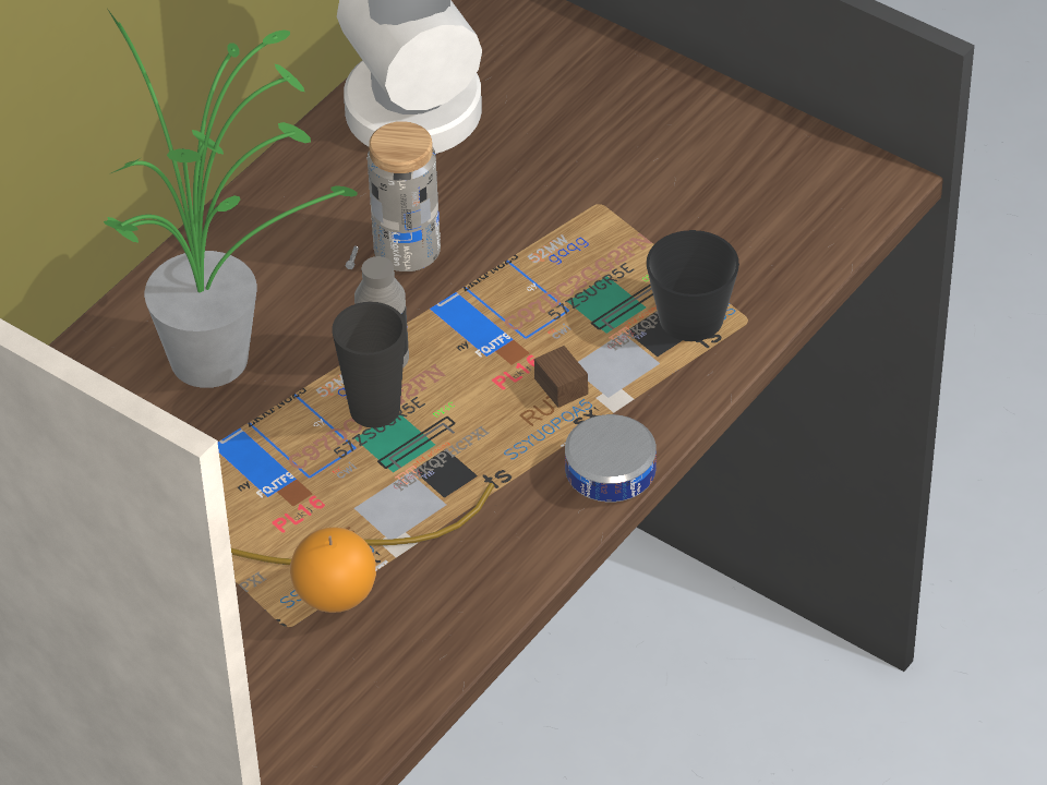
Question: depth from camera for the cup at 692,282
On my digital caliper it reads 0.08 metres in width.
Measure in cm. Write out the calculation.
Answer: Physical size ≈ 8.0 cm (given)
Opposite edges: (651, 285), (733, 285)
Size in pixels = 733 - 651 = 82 px
Focal length ≈ 3540 px
Distance = focal length × physical size / size in pixels = 3540 × 8.0 / 82 = 345.4 cm
